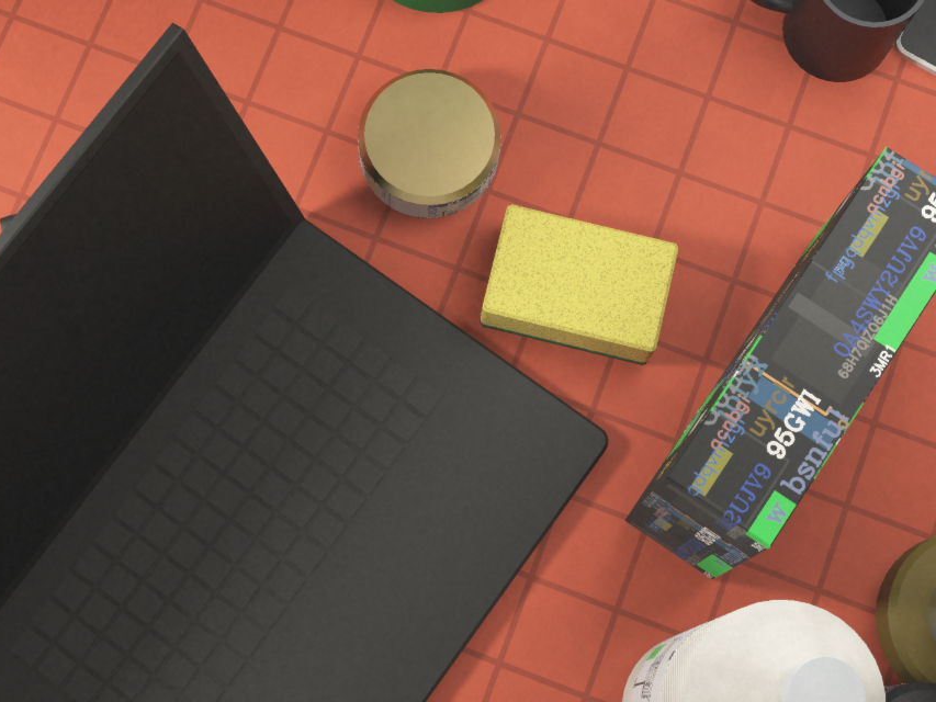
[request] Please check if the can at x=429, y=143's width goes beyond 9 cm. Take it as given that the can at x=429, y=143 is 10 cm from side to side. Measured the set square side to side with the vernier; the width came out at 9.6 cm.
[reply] yes
